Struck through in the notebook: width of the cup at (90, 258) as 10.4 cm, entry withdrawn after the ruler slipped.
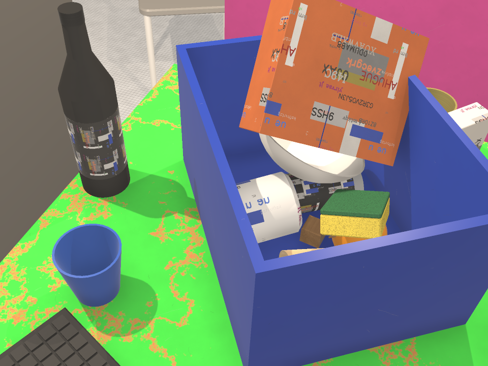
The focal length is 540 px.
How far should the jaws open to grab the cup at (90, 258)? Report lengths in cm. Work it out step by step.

Depth: about 67.3 cm
Edges: (55, 265), (120, 265)
Span in pixels = 120 - 55 = 65 px
Real span = depth * span in pixels / focal length = 67.3 * 65 / 540 = 8.1 cm
